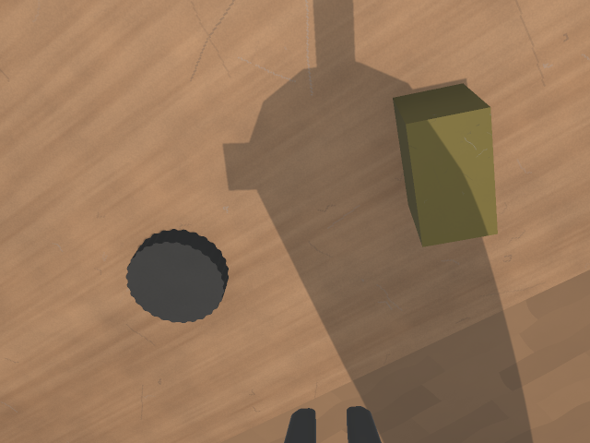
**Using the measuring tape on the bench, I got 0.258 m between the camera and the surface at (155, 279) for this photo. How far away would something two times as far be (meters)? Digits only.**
0.516

